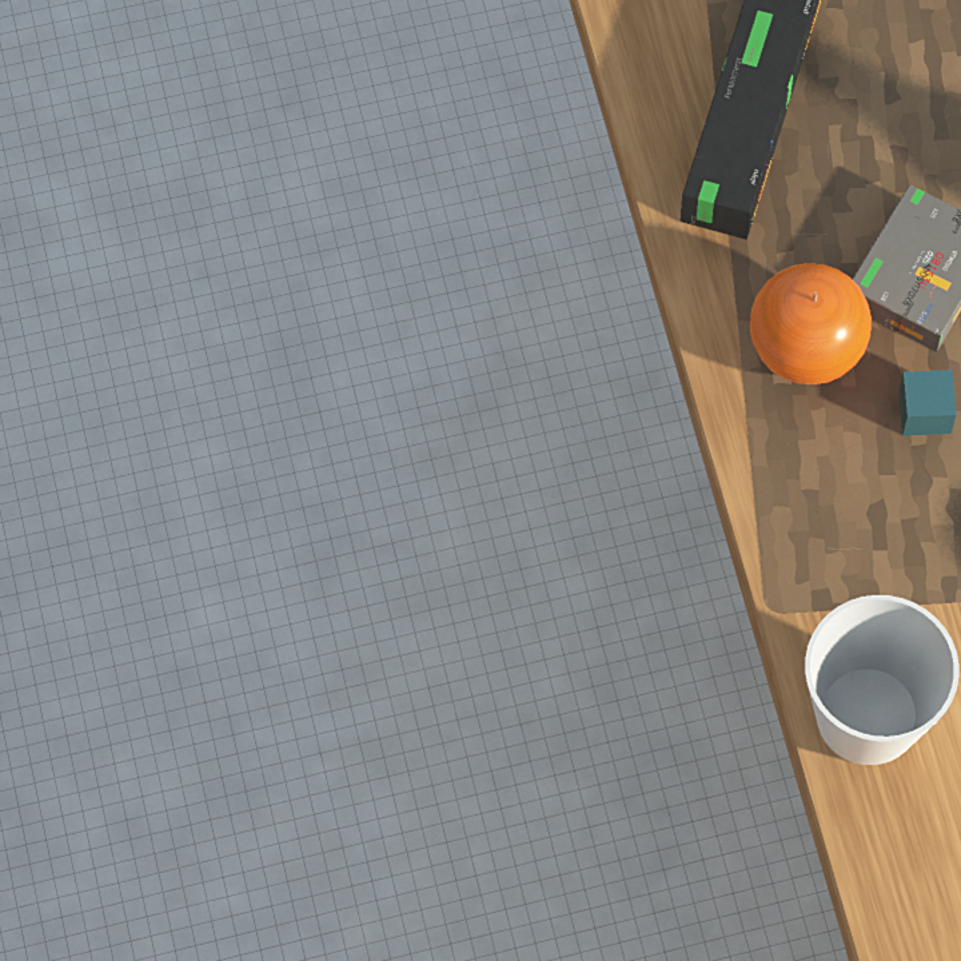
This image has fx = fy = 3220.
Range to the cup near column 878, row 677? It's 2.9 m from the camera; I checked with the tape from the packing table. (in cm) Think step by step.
Depth = 290.0 cm (given)
There's nothing to calculate: the depth is 290.0 cm.
